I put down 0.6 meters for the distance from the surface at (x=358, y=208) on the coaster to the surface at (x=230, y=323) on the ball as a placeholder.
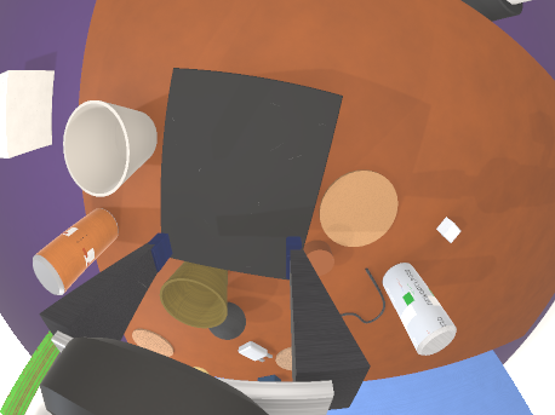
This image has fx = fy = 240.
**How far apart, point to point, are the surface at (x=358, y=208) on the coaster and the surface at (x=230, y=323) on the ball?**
~0.221 meters

